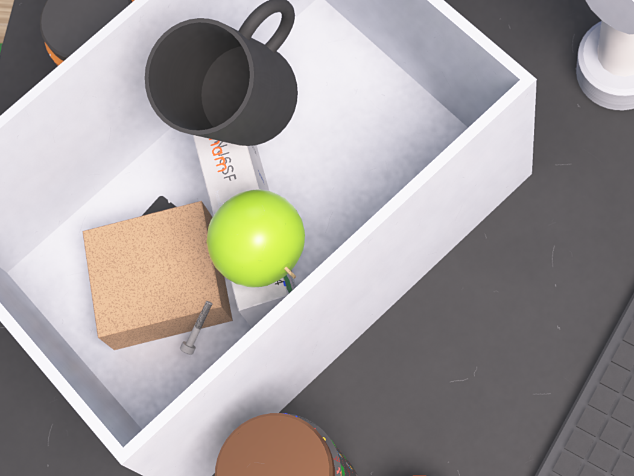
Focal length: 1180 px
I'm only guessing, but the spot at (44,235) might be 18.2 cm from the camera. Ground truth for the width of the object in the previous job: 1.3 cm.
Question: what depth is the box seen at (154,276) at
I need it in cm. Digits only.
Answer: 93.7

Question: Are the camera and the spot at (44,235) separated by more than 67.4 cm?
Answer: Yes.

